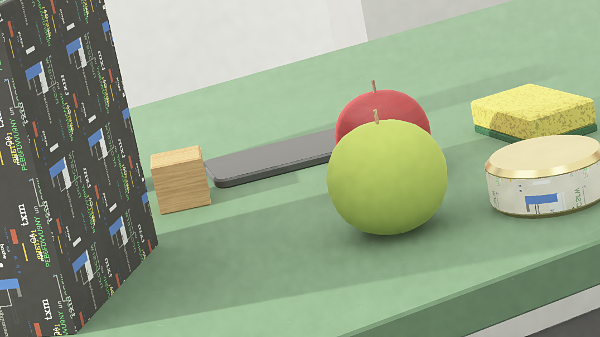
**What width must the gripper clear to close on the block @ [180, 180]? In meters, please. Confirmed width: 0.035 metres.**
0.035

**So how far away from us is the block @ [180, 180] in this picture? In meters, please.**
0.977

